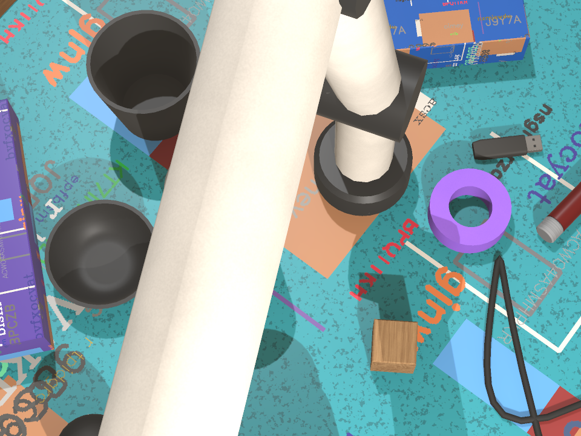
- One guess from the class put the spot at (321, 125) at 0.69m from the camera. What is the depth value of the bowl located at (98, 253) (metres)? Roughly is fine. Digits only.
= 0.93
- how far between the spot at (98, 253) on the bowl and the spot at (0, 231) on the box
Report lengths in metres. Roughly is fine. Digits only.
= 0.07
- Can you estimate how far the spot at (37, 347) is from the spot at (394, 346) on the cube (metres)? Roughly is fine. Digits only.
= 0.25
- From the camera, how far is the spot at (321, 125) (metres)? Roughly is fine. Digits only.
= 0.96
